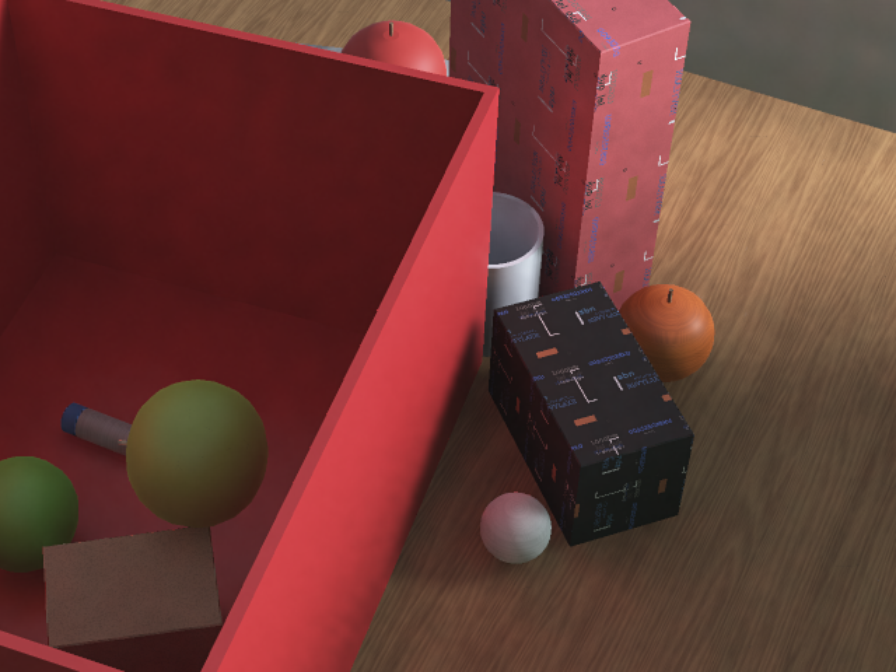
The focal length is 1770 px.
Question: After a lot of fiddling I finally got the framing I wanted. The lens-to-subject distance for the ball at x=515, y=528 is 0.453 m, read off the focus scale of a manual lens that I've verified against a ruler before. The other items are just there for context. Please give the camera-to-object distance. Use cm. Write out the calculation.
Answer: Depth = 45.3 cm (as stated)
No estimate is needed, so the answer is 45.3 cm.
